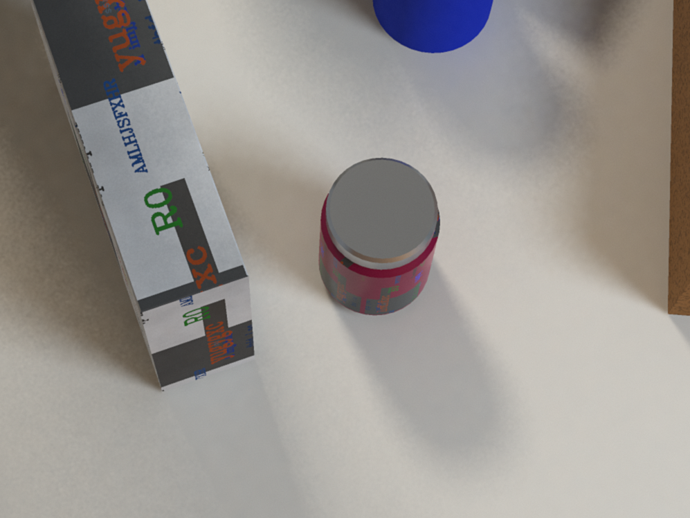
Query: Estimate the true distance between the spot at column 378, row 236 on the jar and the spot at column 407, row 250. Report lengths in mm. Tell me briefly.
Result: Roughly 18 mm in a straight line.
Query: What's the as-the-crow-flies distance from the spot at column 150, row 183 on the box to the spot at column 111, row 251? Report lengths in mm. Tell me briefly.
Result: Approximately 167 mm.
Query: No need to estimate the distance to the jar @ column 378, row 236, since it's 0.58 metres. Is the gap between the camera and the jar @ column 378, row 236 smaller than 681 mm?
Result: Yes.
